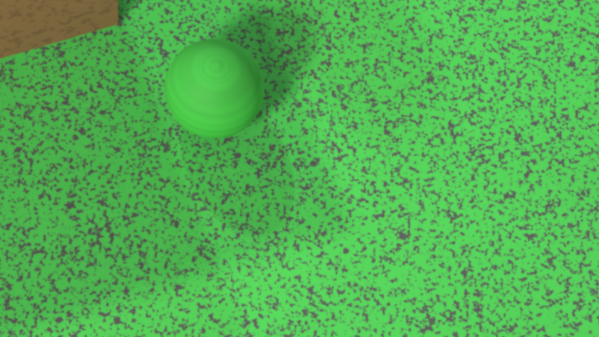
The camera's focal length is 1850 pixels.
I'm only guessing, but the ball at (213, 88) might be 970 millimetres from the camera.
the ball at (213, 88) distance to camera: 717 millimetres
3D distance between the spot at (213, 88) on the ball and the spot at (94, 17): 70 millimetres
